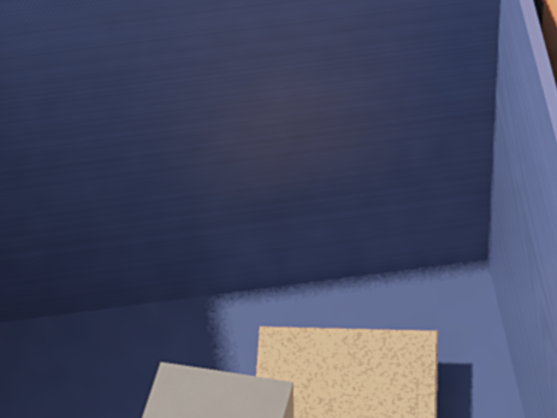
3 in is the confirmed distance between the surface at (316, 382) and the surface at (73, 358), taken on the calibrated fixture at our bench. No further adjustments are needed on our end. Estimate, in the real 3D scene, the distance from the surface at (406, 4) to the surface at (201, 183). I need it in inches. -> 3 in
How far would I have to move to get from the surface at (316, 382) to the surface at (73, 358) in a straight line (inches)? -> 3 in
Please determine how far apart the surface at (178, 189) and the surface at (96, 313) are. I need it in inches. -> 2 in
